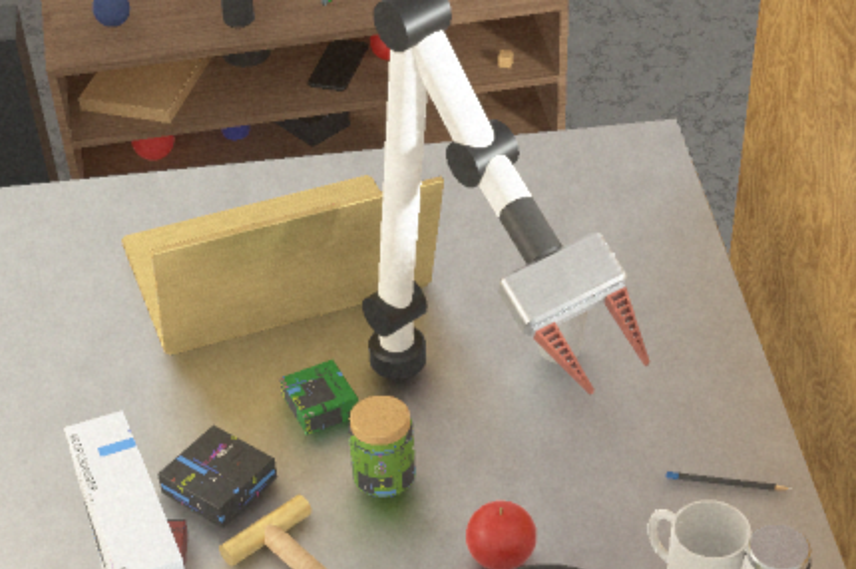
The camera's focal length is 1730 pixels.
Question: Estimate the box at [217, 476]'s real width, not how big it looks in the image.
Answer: ~0.1 meters

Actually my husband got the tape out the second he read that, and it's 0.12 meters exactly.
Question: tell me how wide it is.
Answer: 0.12 meters

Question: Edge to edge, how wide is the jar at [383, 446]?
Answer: ~0.08 meters

